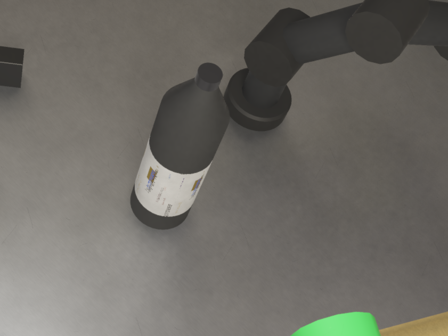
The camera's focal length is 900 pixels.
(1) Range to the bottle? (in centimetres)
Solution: Approximately 110.2 cm.
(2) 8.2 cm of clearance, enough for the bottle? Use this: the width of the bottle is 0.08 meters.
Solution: yes
